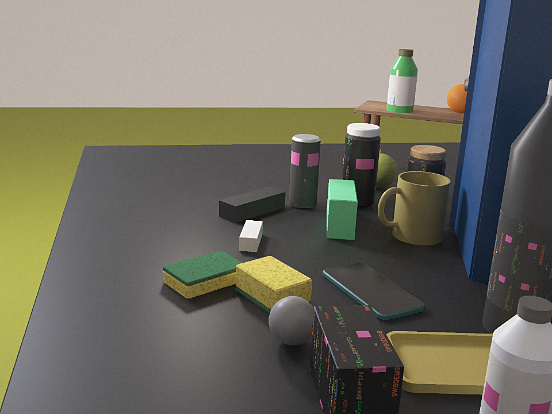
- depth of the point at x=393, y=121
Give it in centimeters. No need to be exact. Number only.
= 513
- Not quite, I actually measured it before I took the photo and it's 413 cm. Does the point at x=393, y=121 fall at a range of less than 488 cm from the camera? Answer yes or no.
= yes
